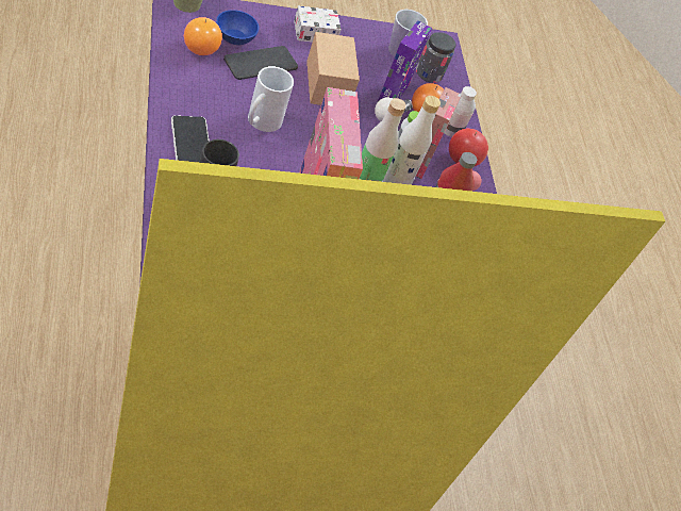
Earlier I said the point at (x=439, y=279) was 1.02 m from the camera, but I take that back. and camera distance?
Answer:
about 1.5 m
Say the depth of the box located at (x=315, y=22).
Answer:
about 2.13 m
